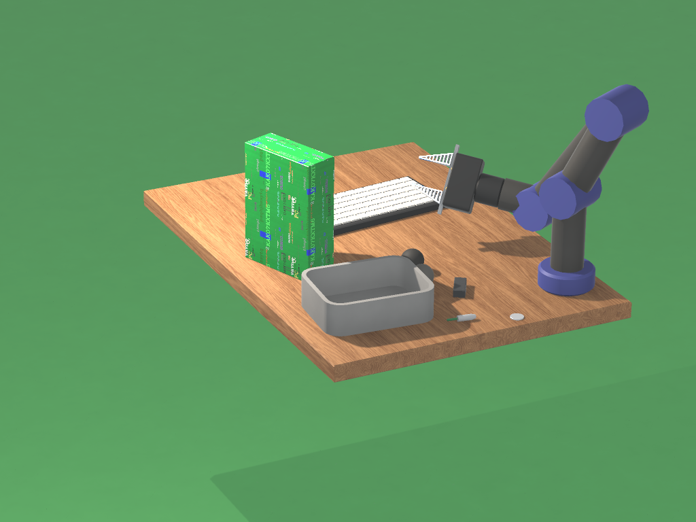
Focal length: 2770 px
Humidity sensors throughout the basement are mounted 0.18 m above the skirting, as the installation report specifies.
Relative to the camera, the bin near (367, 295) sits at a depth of 4.52 m.
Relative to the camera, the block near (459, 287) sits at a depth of 4.53 m.
